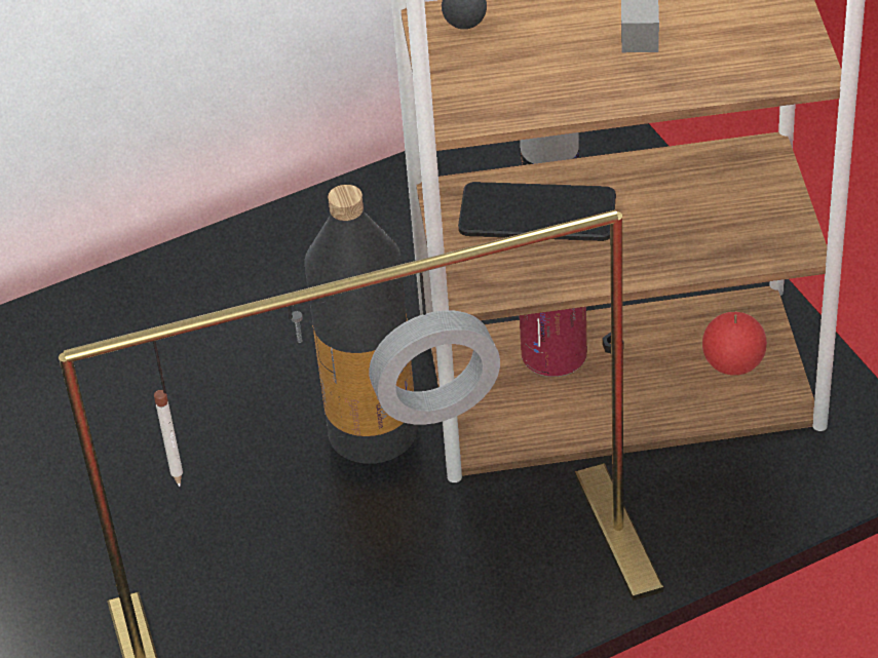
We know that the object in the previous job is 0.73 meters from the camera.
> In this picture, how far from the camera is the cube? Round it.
Close to 2.1 meters.
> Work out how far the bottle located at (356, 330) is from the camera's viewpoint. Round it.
2.2 meters from the camera.
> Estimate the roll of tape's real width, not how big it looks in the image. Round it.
I'd say 0.1 meters.
